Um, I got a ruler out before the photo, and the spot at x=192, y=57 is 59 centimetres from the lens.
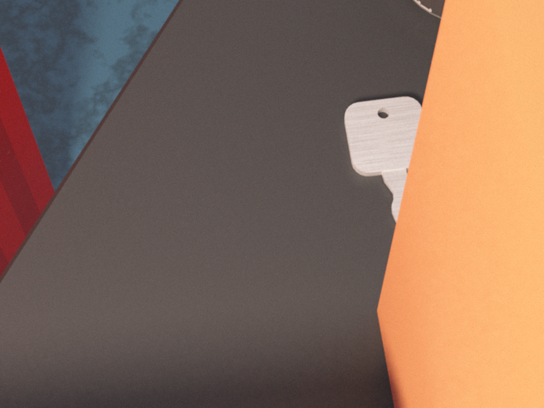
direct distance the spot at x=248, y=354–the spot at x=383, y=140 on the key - 10.8 centimetres
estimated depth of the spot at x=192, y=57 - 59 centimetres
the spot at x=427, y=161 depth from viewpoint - 38.2 centimetres
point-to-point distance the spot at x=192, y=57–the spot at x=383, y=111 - 8.6 centimetres
